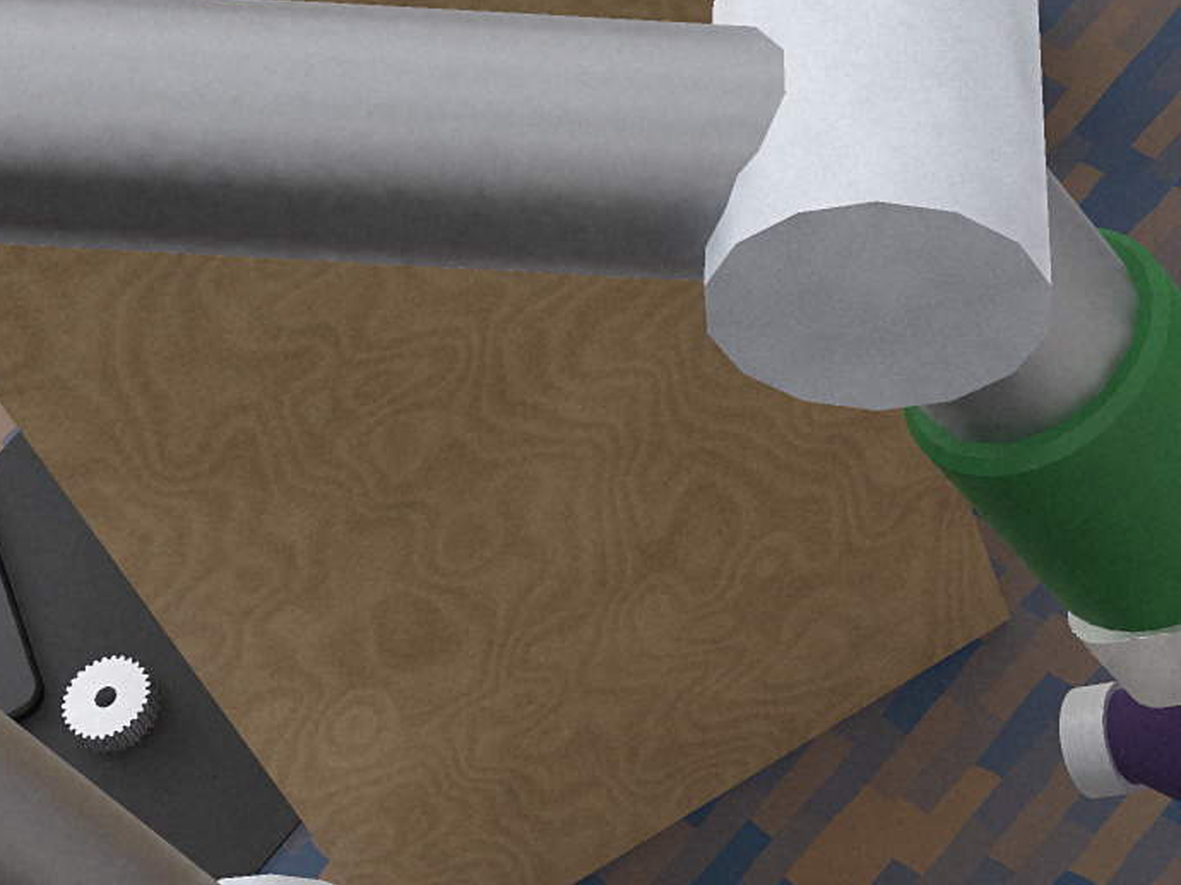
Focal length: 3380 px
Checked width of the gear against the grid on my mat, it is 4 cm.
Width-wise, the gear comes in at 4 cm.
